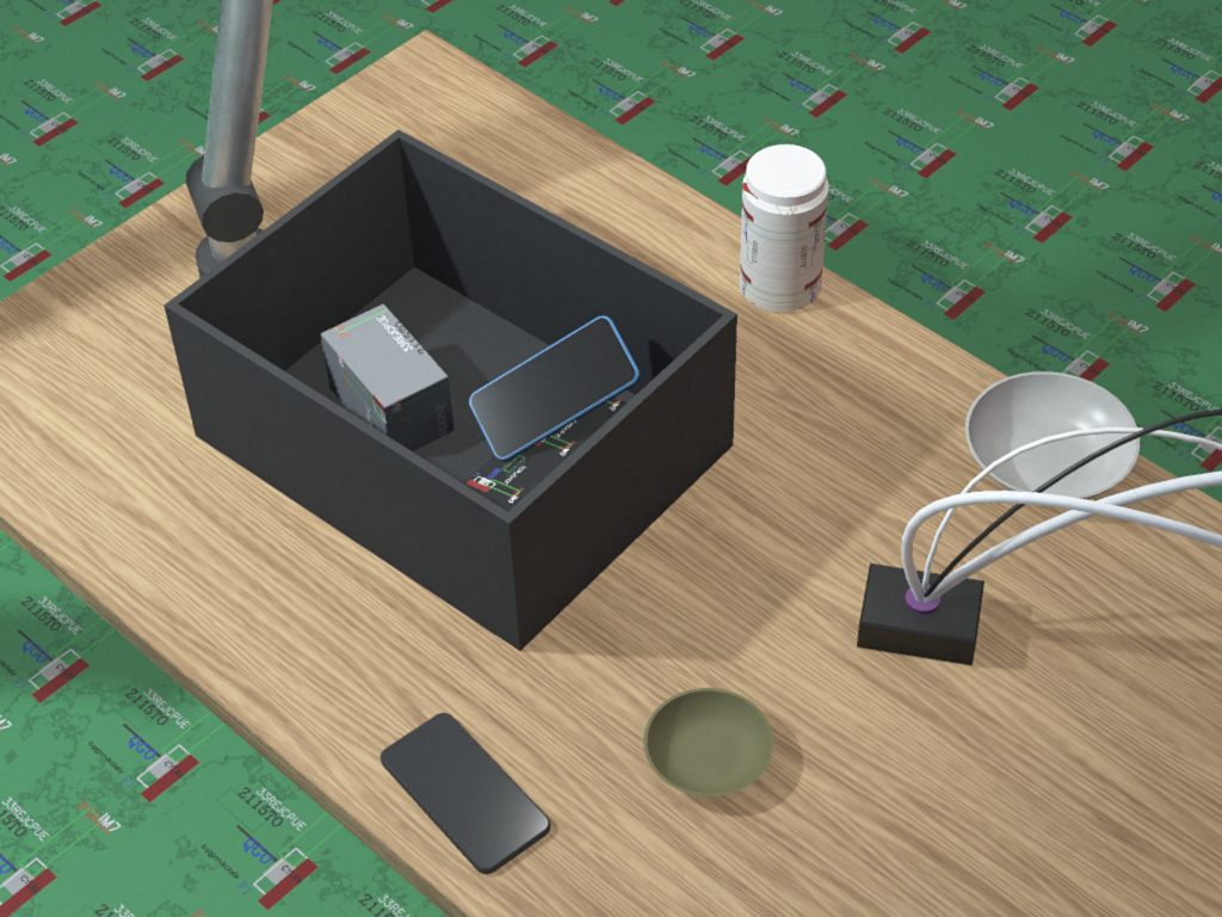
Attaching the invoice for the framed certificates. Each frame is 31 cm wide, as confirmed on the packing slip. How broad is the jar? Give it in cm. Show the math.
Depth ~ 206.0 cm
Edge pixels: (741, 226), (824, 229)
Size in the image = sqrt((824 - 741)**2 + (229 - 226)**2) = 83 px
Focal length ~ 2190 px
True size = depth * size in the image / focal length = 206.0 * 83 / 2190 = 7.8 cm
